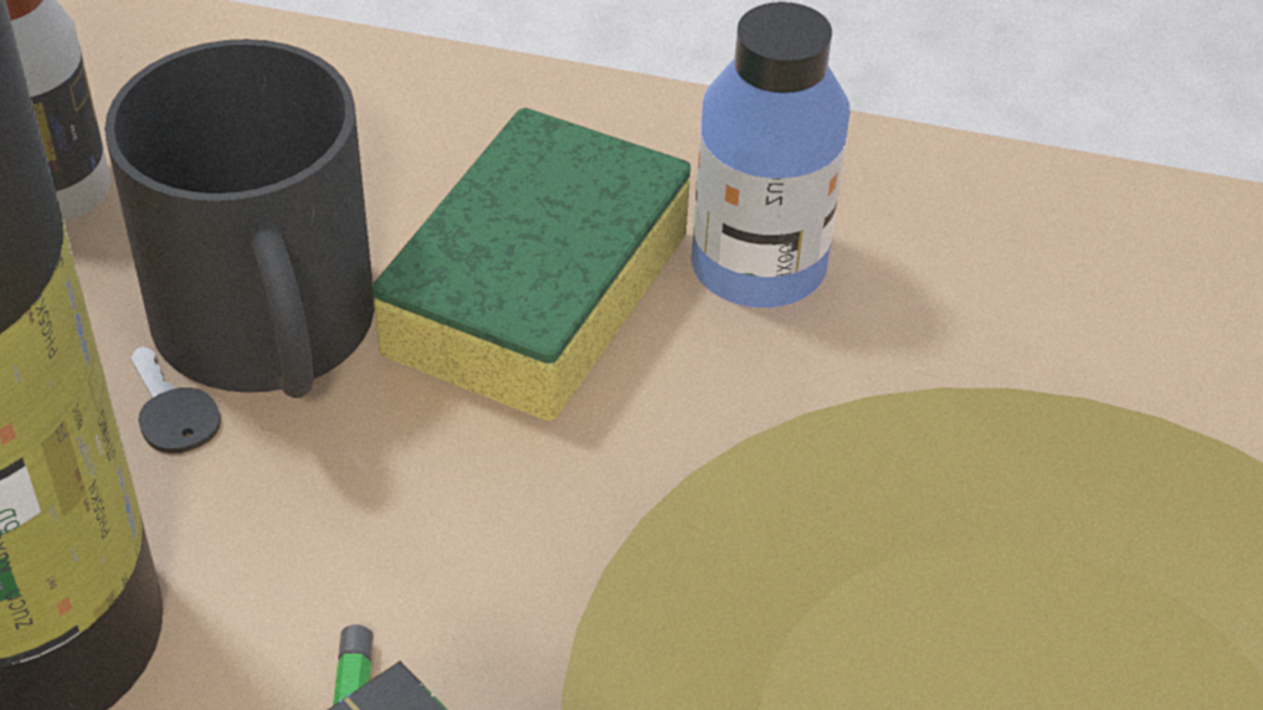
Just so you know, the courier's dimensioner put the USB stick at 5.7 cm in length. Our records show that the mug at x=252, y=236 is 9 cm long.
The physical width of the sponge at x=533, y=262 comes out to 5.8 cm.
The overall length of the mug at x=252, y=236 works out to 9 cm.
